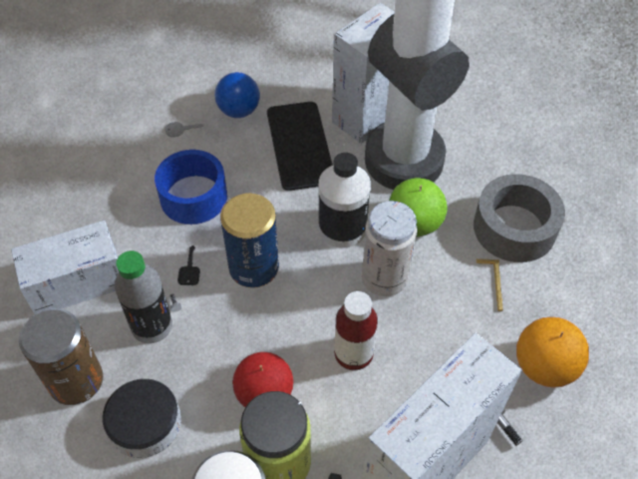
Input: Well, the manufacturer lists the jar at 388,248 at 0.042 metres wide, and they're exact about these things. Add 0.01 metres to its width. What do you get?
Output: It works out to 0.052 metres.
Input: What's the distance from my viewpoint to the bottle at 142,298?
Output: That's 0.676 metres.
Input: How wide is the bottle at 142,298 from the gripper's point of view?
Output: 0.037 metres
